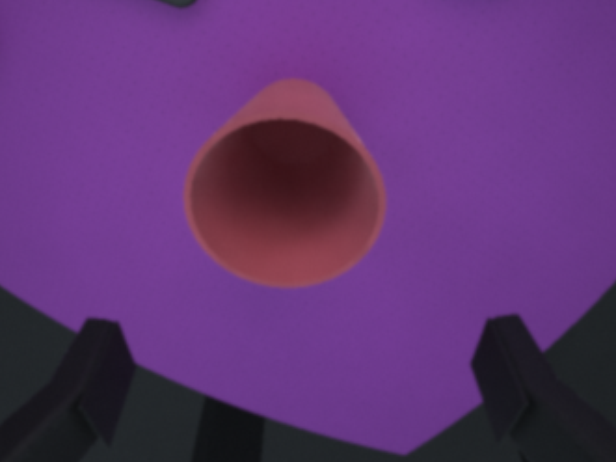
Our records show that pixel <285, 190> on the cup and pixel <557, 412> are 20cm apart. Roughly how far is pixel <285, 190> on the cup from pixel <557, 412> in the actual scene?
20cm
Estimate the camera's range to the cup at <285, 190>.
26cm
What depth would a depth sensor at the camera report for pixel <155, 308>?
36cm
